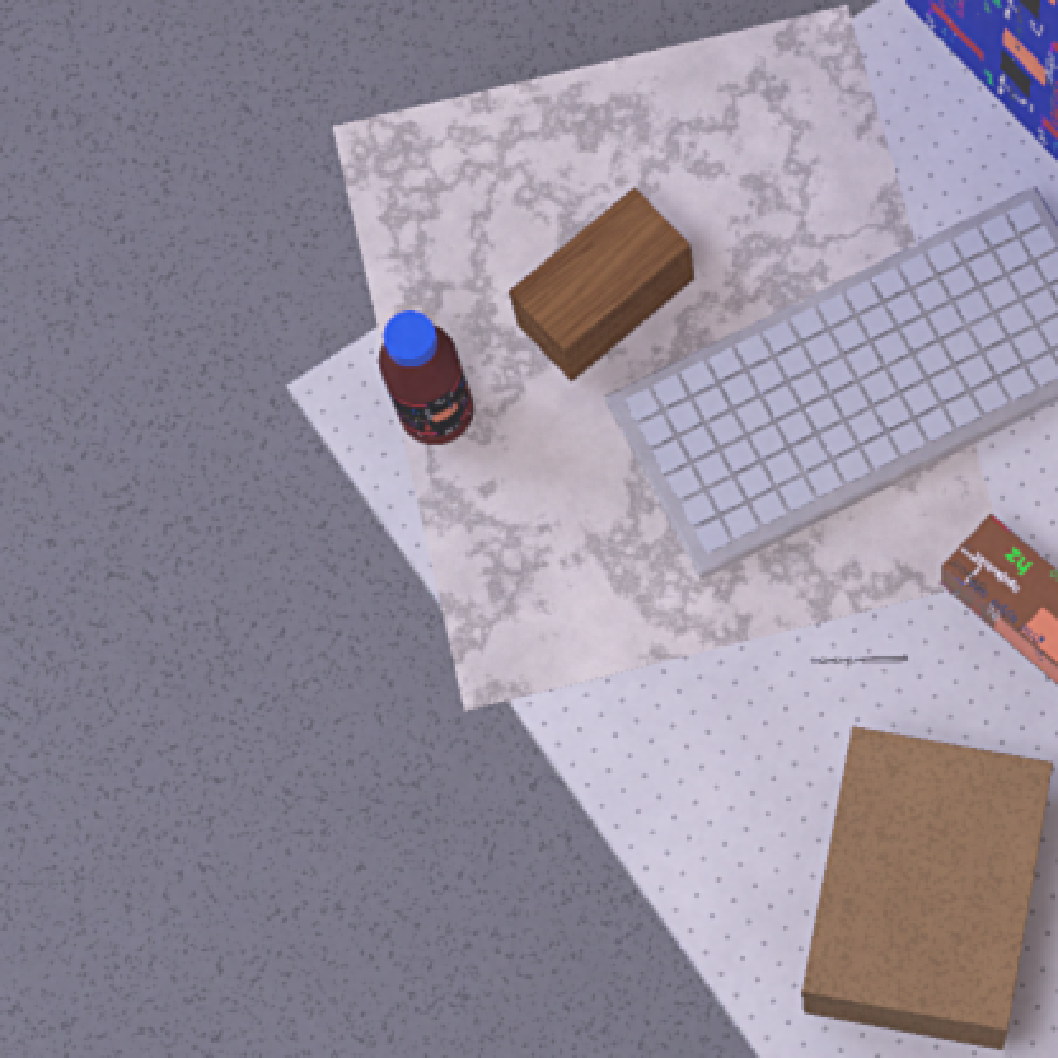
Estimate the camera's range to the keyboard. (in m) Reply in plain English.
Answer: The depth of the keyboard is 1.95 meters.
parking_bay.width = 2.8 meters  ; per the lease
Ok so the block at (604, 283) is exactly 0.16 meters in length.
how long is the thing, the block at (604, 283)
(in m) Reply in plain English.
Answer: The overall length of the block at (604, 283) works out to 0.16 meters.
